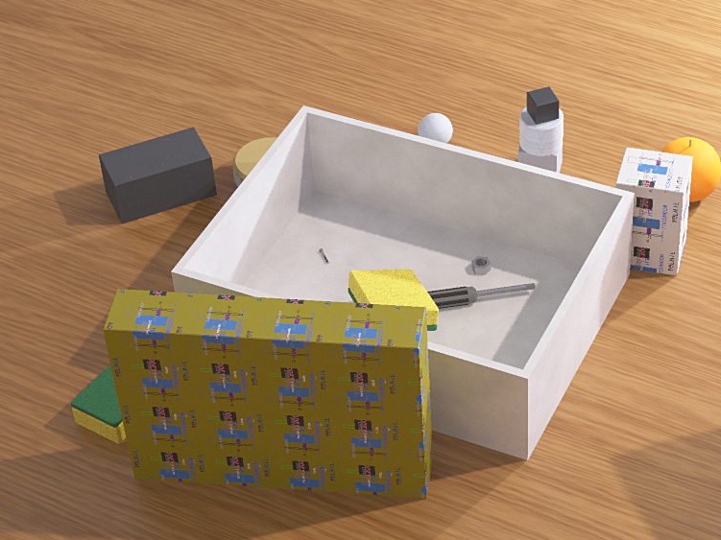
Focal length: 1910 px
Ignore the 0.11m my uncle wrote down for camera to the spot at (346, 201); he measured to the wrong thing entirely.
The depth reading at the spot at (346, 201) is 2.24m.
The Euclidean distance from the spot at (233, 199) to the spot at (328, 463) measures 0.34m.
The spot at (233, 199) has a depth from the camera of 2.08m.
